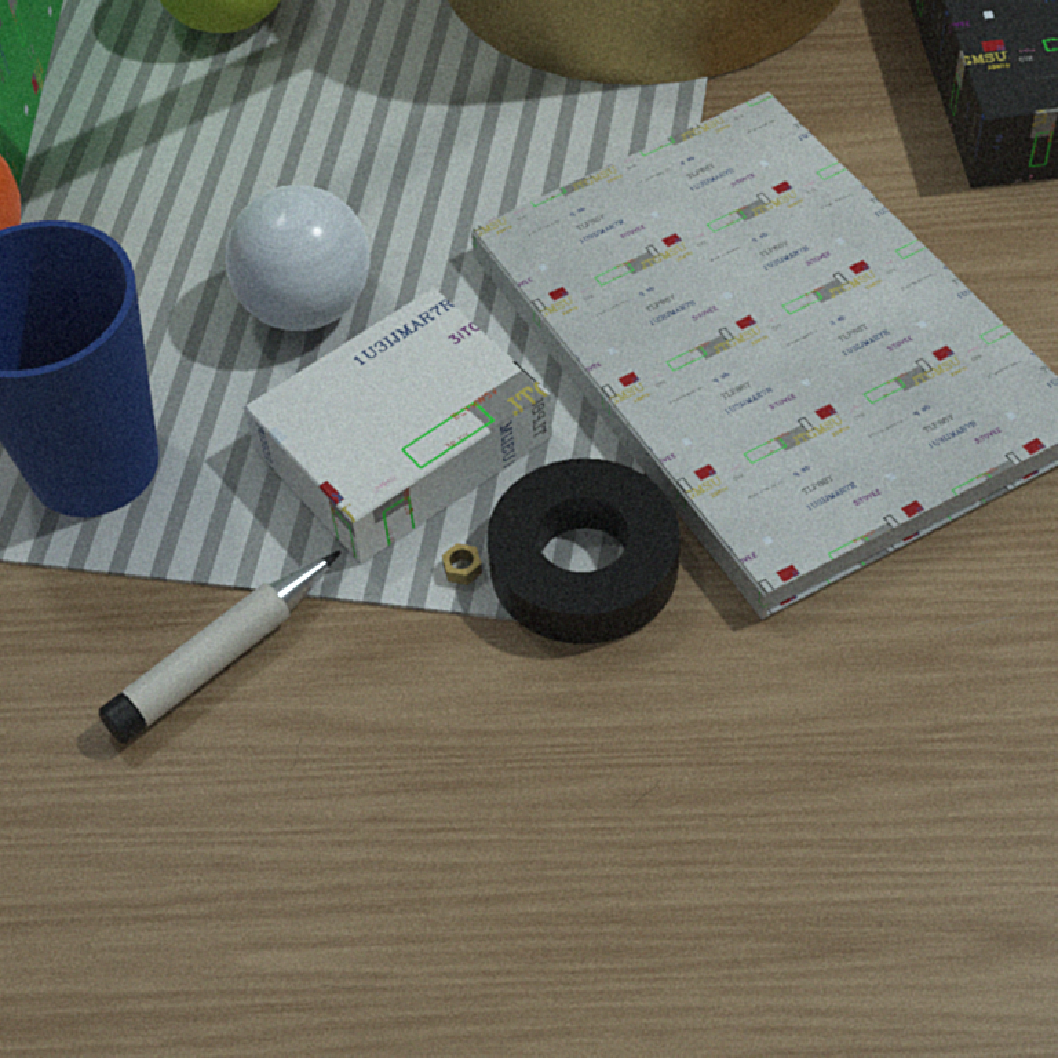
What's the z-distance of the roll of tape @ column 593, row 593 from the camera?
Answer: About 665 mm
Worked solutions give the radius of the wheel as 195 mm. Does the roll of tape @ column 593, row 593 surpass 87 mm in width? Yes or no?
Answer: No
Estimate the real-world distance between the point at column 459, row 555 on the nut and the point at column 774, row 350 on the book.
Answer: About 143 mm
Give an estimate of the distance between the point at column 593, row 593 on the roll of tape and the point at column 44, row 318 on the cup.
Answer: About 229 mm
